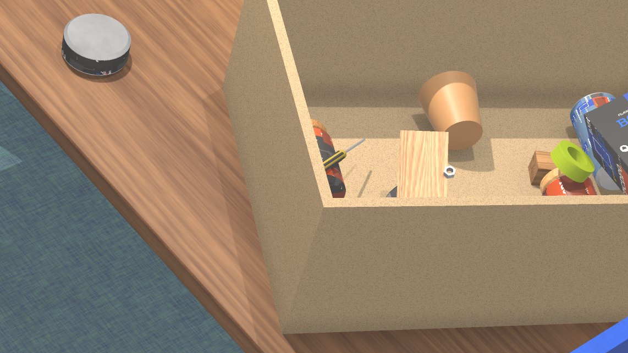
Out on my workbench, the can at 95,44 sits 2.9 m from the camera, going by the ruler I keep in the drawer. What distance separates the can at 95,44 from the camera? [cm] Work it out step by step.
Depth = 290.0 cm (as stated)
So the depth is 290.0 cm.
